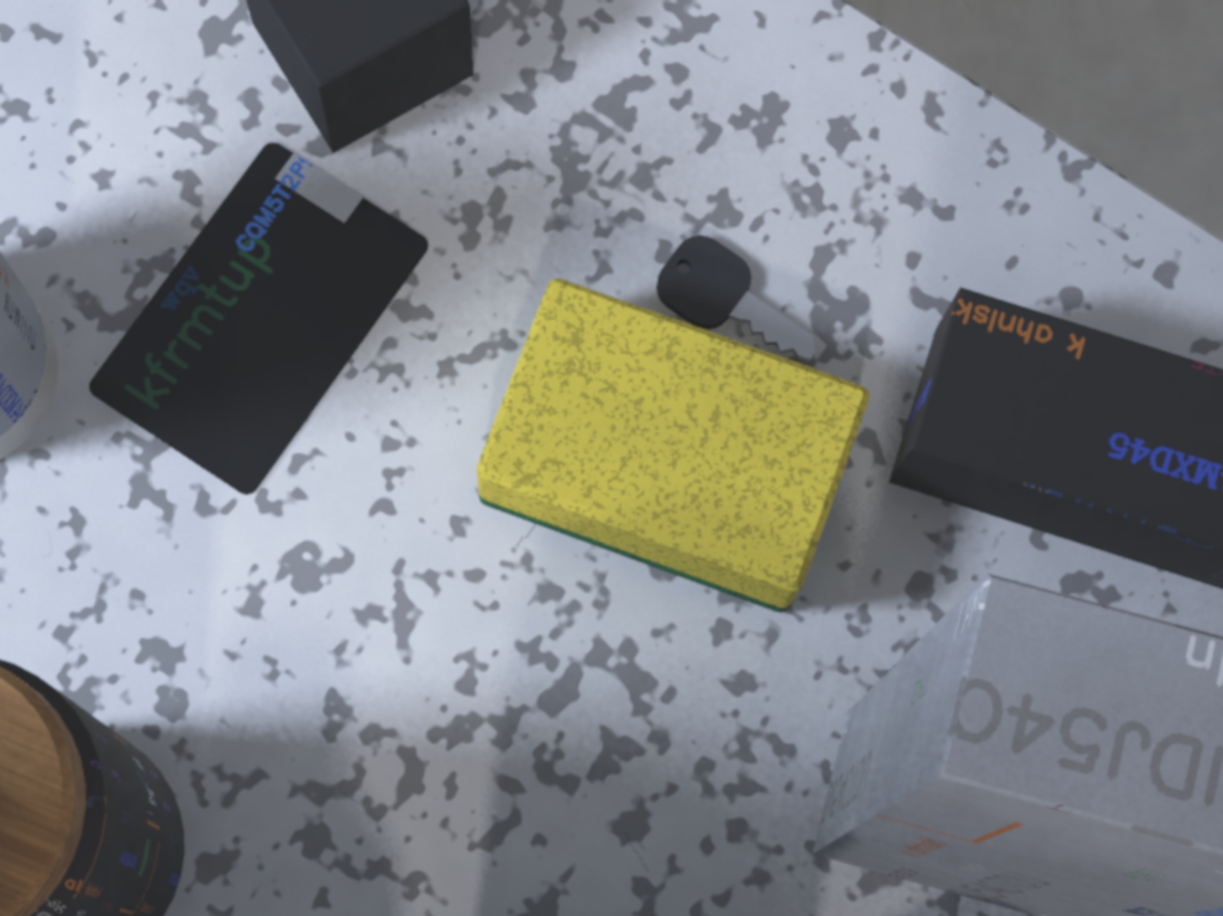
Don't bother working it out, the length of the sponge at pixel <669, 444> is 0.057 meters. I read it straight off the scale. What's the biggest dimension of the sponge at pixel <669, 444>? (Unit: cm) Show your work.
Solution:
Actual size ≈ 5.7 cm (your figure)
So the length is 5.7 cm.
